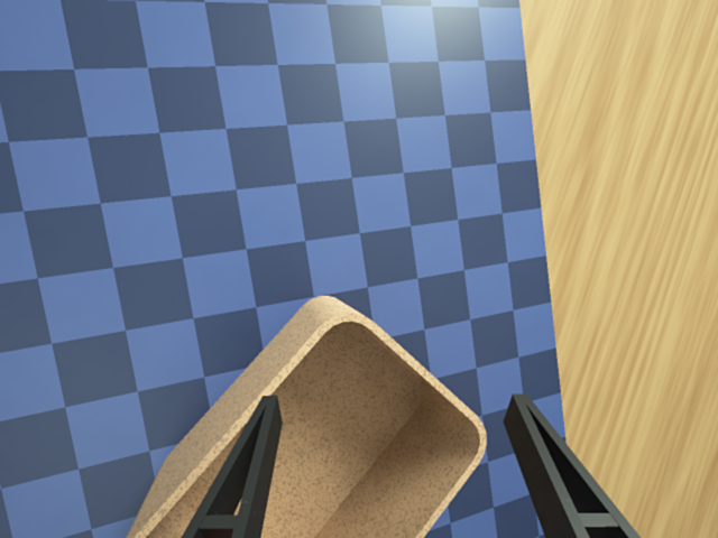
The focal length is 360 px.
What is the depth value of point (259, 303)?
6.5 inches
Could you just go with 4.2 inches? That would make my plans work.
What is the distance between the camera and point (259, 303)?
6.5 inches
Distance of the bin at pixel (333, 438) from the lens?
6.8 inches
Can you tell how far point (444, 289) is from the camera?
7.4 inches
